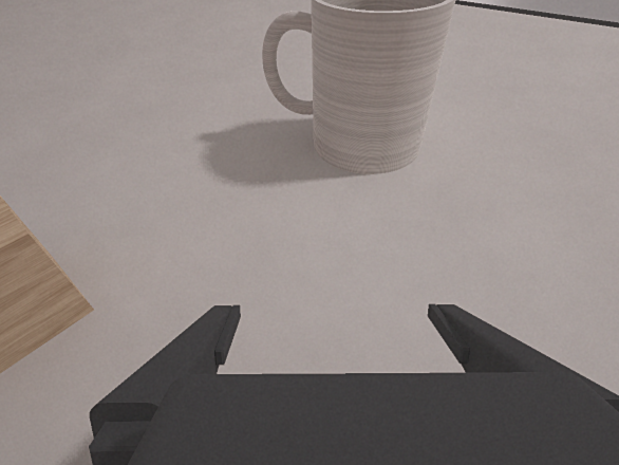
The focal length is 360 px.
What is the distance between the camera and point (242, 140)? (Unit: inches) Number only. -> 10.9
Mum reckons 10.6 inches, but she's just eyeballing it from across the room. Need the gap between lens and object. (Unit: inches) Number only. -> 10.9
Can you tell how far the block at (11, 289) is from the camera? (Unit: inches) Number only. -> 5.5
